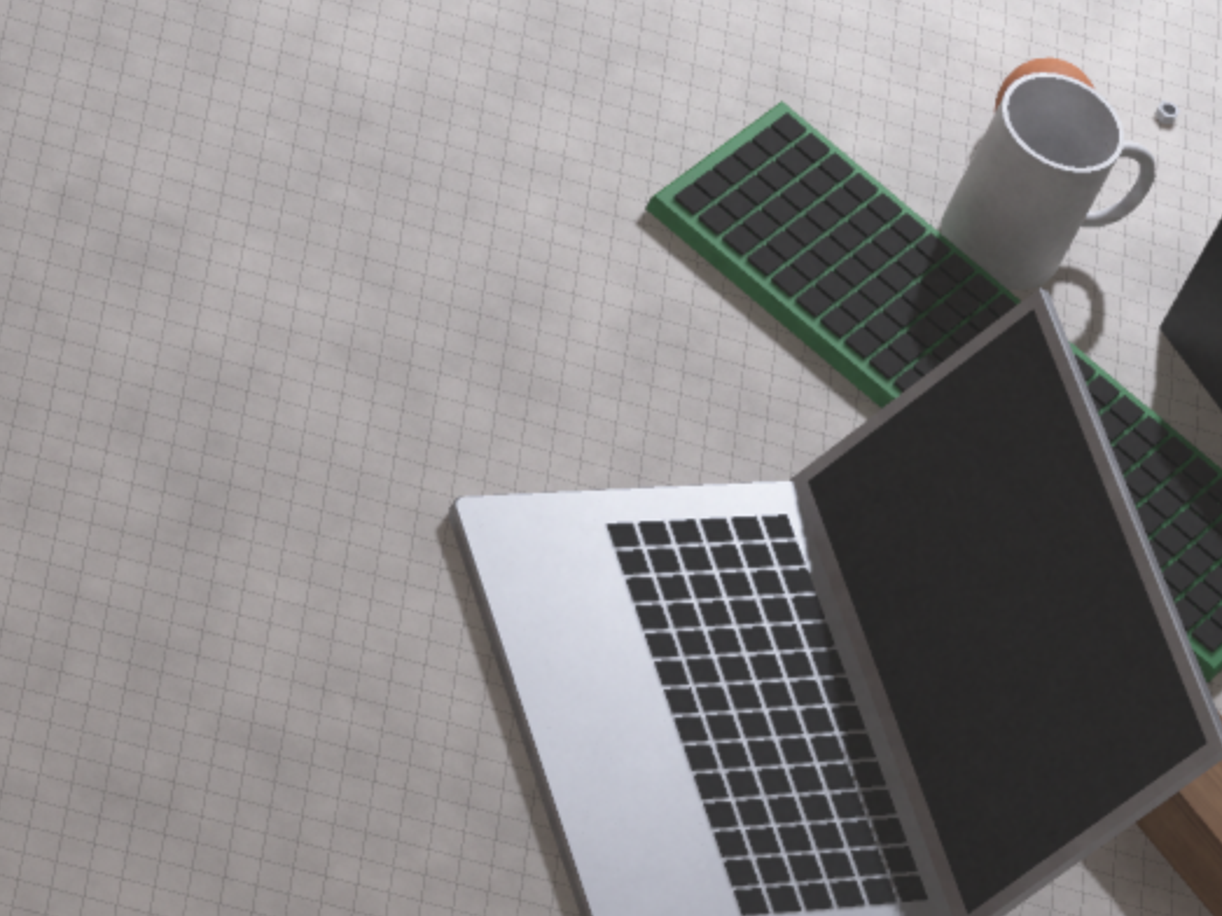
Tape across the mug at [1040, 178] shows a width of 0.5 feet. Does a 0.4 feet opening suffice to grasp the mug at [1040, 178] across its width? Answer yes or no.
no

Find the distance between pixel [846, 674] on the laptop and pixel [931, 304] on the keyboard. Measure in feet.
1.2 feet

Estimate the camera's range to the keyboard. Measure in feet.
15.3 feet

